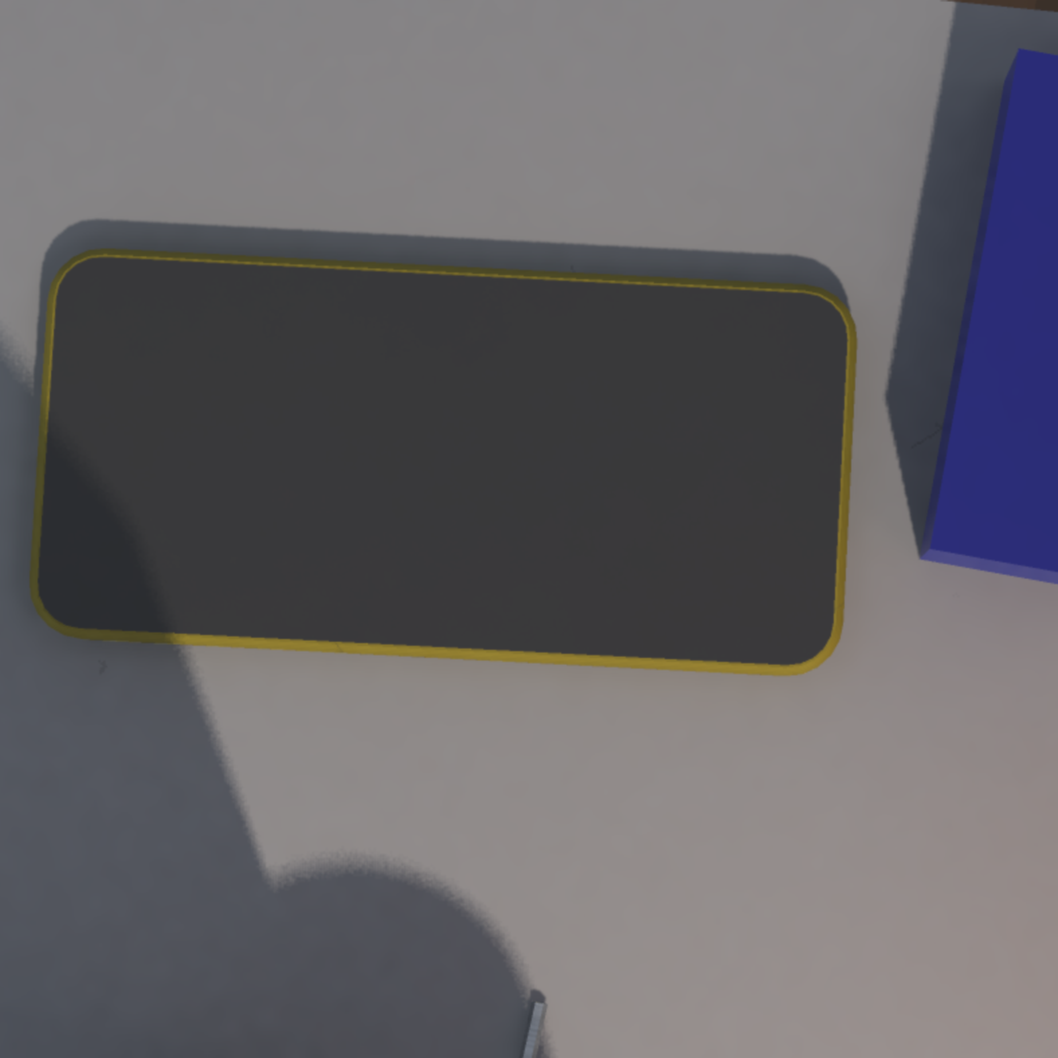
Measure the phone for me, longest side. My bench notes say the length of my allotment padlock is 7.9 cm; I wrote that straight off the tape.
16 cm

